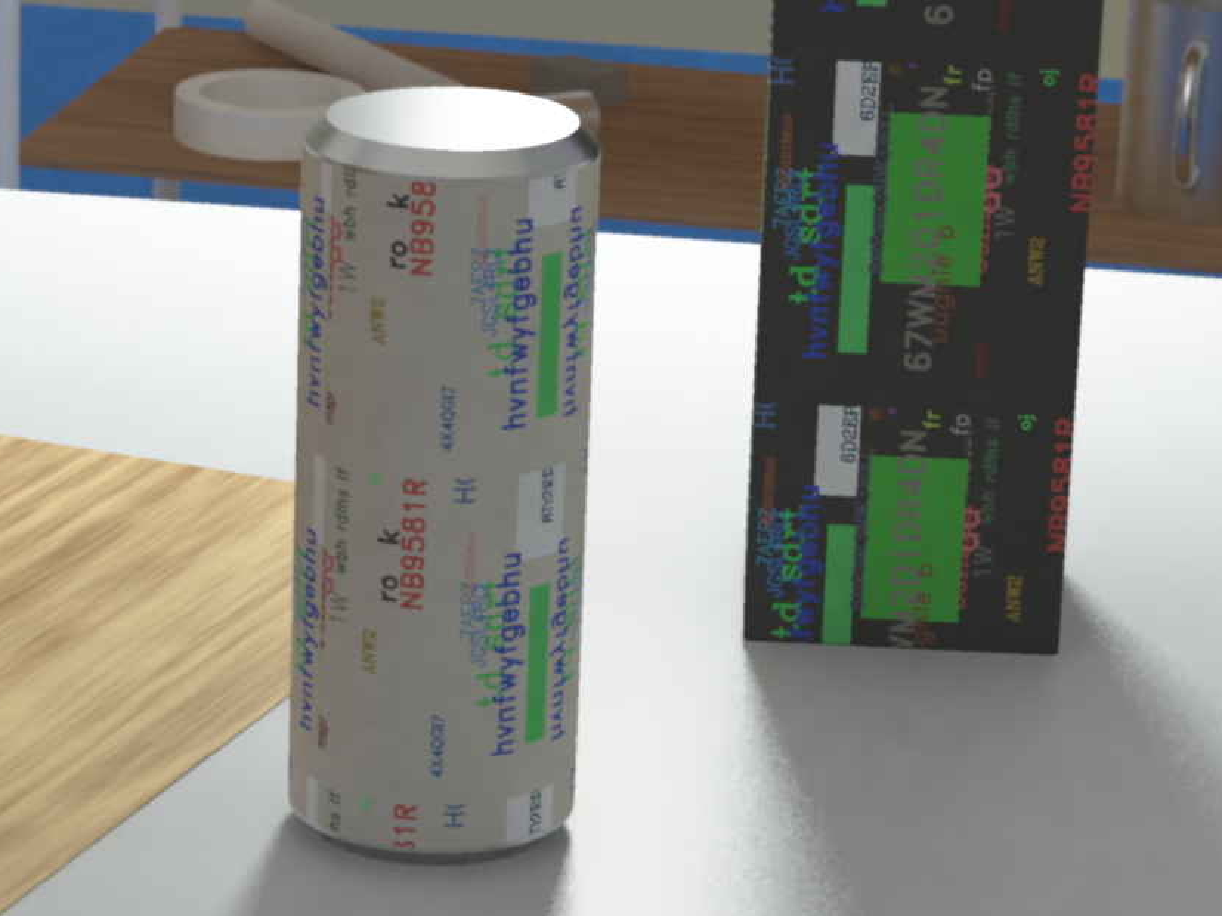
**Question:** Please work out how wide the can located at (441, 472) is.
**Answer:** Measured across, the can located at (441, 472) comes to 0.053 m.

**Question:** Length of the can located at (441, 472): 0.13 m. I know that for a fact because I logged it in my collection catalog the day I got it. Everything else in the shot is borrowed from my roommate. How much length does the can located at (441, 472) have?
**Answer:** The true length of the can located at (441, 472), not its pixel size, is 0.13 m.

